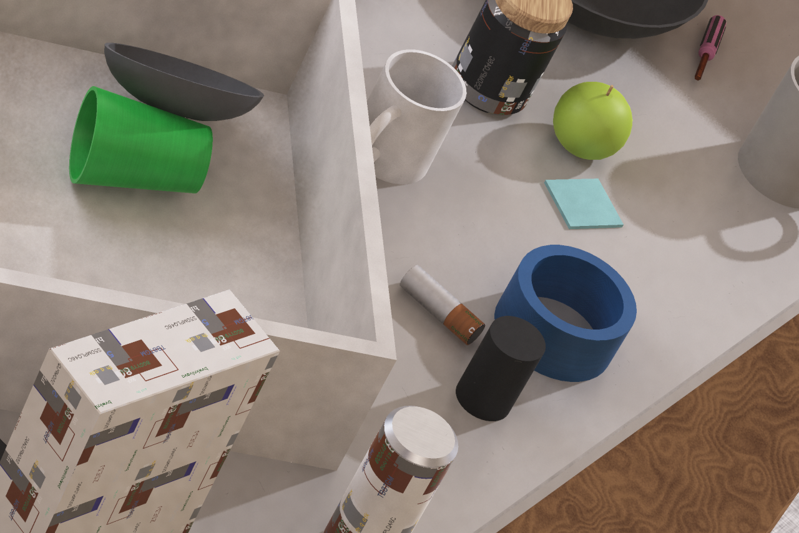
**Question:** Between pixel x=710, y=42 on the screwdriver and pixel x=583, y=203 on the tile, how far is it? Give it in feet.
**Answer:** ~0.9 ft

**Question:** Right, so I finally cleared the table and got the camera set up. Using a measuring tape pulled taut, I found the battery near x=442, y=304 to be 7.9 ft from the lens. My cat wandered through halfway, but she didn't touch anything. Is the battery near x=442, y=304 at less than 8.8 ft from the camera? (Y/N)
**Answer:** Y

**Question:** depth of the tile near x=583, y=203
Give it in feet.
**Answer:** That's 8.5 ft.

